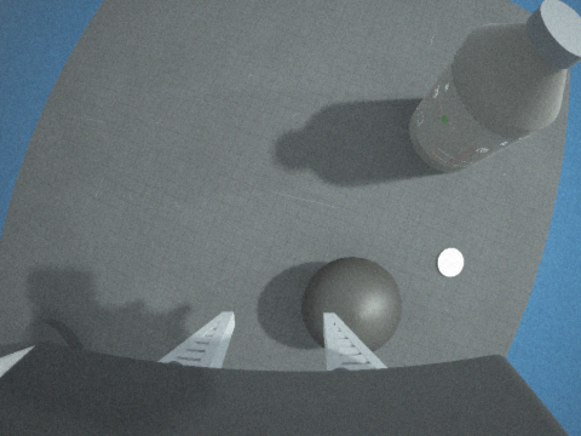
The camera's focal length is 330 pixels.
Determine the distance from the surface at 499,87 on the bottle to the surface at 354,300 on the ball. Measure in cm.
13.6 cm or so.
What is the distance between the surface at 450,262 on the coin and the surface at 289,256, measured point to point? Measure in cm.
Close to 12.7 cm.
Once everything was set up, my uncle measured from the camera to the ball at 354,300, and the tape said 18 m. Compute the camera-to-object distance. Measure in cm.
It looks closer to 18.2 cm, so I'd double-check that 18 m.
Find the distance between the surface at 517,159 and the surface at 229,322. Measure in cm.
The distance is about 26.9 cm.
